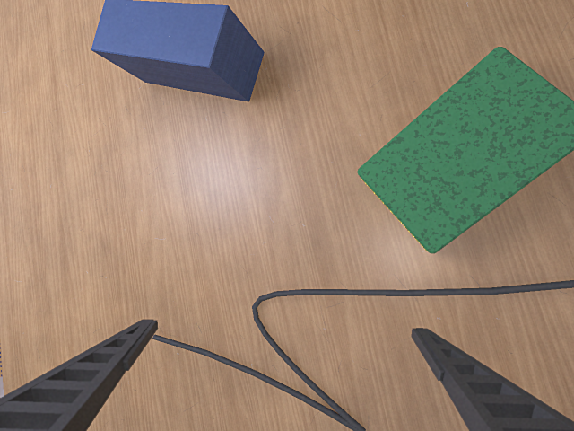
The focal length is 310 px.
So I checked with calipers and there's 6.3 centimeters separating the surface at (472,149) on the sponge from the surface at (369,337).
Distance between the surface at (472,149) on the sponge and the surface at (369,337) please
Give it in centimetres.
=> 6.3 centimeters
